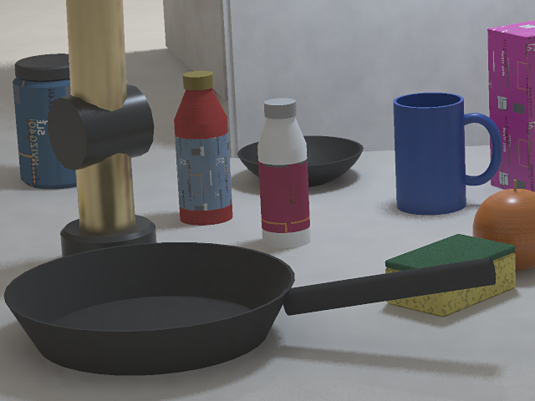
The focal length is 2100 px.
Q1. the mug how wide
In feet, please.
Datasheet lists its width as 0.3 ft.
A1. 0.3

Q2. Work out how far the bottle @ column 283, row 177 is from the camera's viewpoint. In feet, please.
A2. 5.6

